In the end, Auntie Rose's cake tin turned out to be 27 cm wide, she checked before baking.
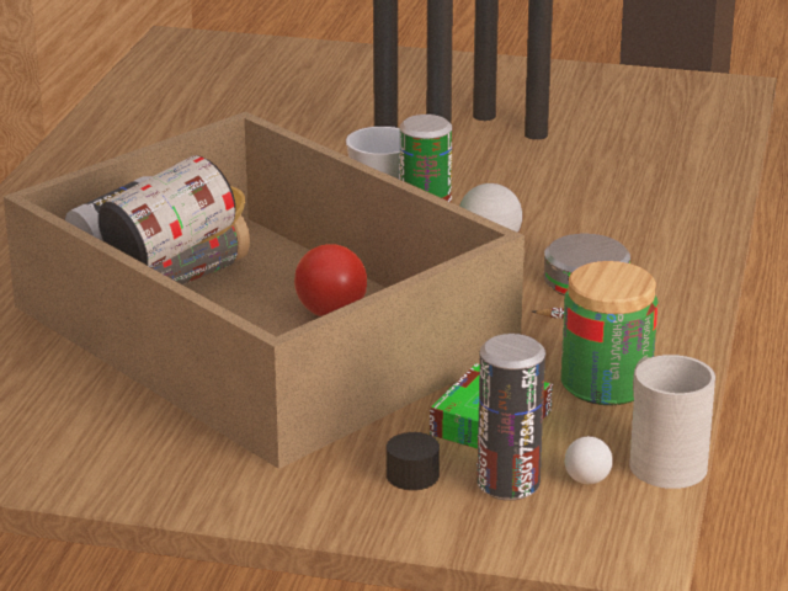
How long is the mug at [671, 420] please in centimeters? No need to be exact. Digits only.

11

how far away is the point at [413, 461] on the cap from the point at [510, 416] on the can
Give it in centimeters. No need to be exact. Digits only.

10

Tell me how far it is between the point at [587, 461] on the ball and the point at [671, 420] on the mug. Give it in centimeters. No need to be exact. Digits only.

8

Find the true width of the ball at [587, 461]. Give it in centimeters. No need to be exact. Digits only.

4

